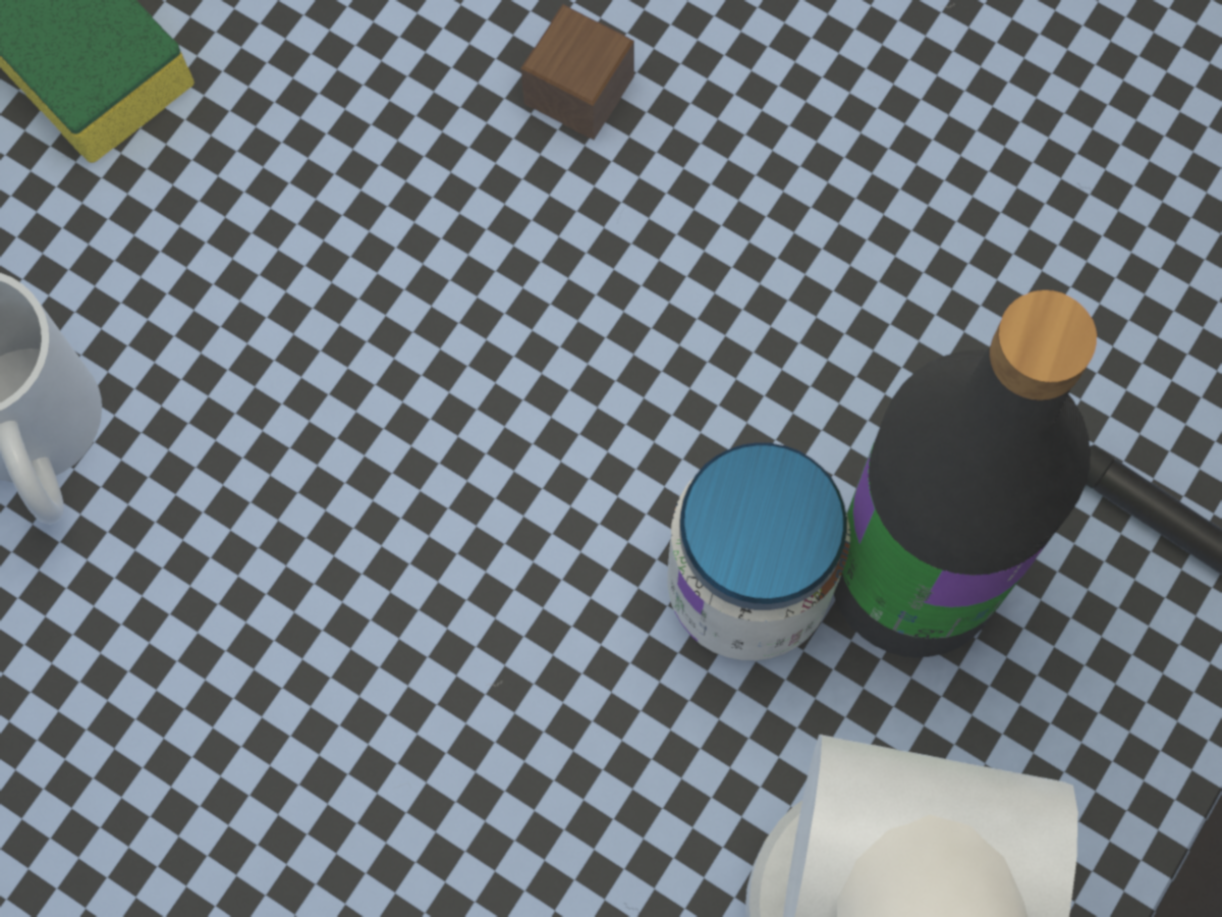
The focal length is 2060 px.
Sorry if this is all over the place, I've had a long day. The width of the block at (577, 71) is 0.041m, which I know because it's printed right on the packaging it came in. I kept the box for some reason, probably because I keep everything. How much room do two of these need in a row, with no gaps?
0.082m.
